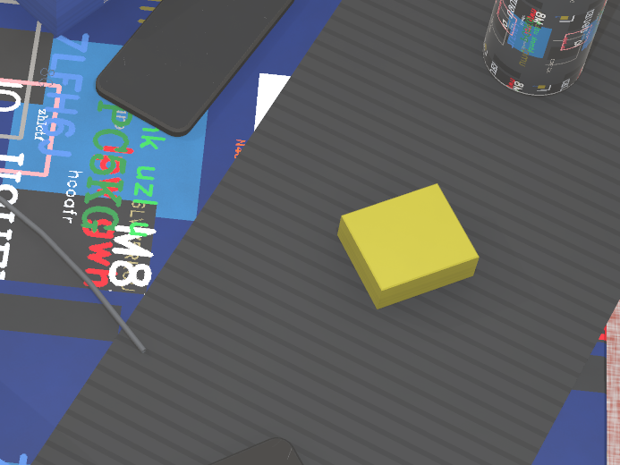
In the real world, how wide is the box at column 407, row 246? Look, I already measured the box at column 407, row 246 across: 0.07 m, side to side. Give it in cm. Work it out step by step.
True size ≈ 7.0 cm (given)
So the width is 7.0 cm.
